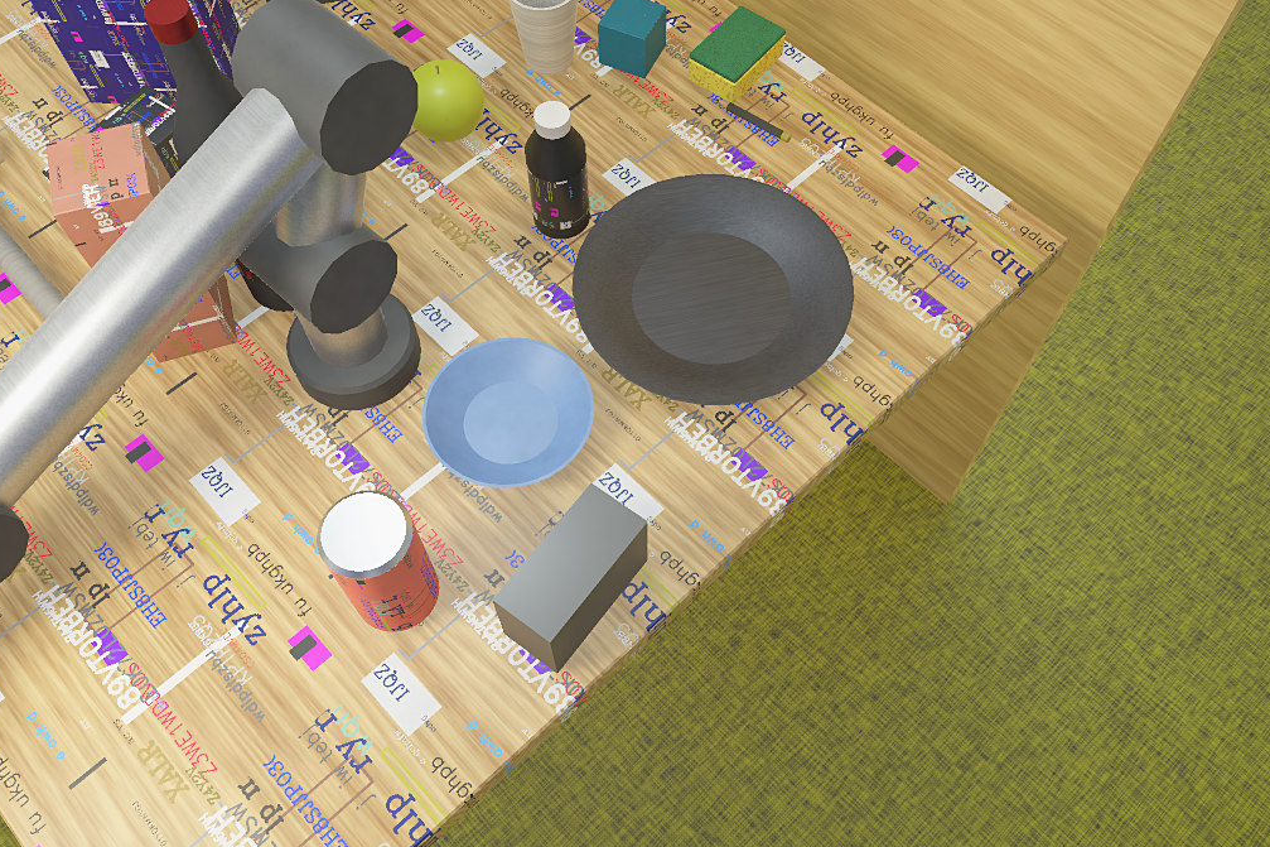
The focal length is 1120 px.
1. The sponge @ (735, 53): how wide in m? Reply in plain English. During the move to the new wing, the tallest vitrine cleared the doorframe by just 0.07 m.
The sponge @ (735, 53) measures 0.064 m across.
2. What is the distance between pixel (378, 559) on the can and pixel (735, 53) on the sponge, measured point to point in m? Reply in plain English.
As the crow flies, pixel (378, 559) on the can to pixel (735, 53) on the sponge is 0.631 m.
